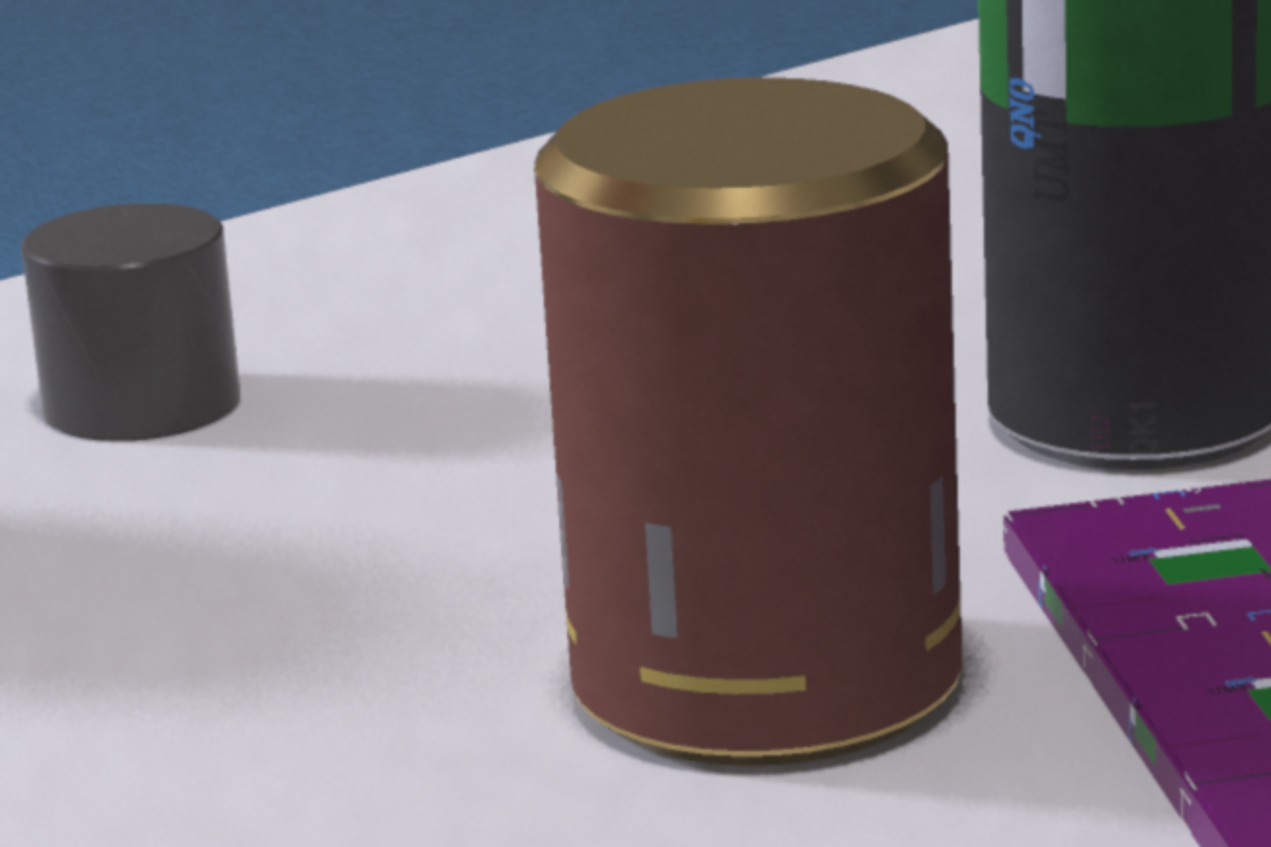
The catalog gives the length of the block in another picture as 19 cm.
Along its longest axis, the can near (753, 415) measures 12.6 cm.
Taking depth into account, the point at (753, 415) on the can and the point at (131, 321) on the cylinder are 22.9 cm apart.
